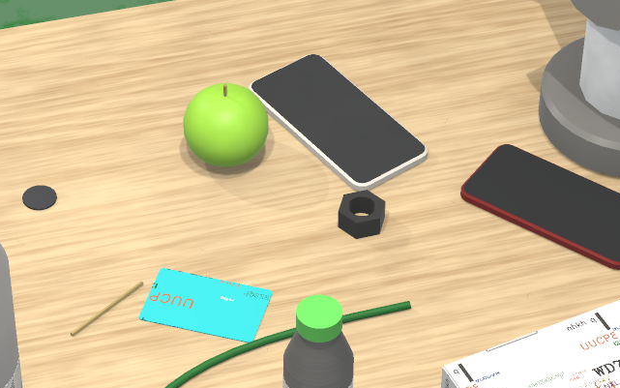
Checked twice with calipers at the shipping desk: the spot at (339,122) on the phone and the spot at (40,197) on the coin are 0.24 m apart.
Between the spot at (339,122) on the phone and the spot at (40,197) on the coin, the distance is 0.24 m.
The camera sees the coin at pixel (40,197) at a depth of 1.84 m.
